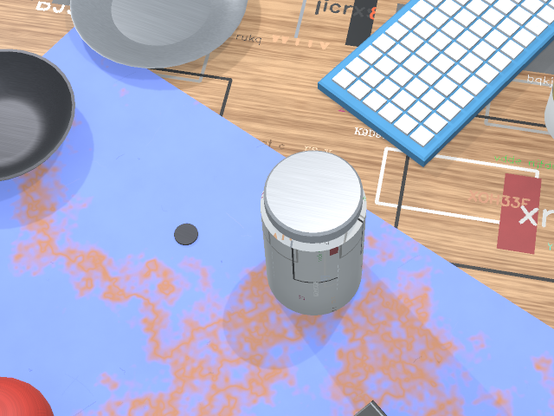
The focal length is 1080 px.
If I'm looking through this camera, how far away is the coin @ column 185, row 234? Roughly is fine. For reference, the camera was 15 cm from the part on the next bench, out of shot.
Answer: Around 95 cm.
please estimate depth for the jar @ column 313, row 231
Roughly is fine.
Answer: Roughly 79 cm from the viewpoint.
